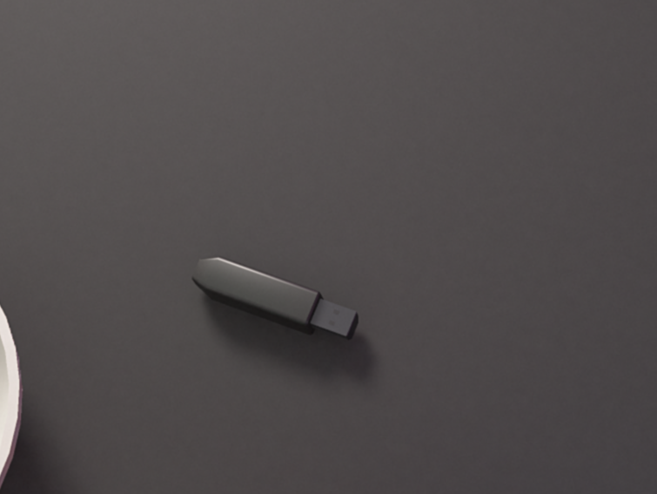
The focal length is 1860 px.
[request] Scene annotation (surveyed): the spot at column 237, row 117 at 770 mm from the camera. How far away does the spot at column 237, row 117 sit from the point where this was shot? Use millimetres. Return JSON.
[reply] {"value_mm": 770}
